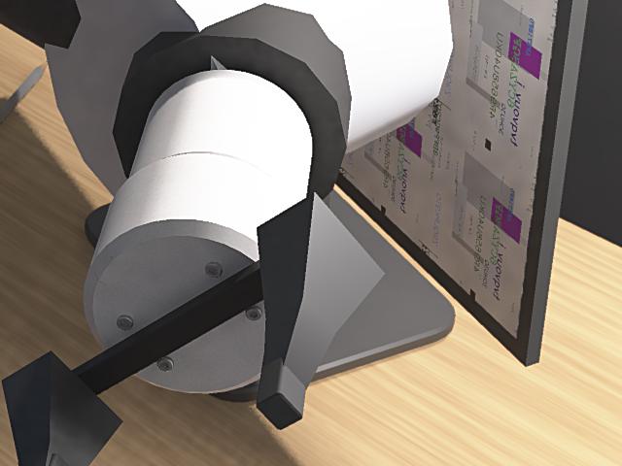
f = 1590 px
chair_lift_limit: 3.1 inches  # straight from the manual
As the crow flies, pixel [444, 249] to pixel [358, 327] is 7 inches.
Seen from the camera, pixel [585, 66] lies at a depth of 53.8 inches.
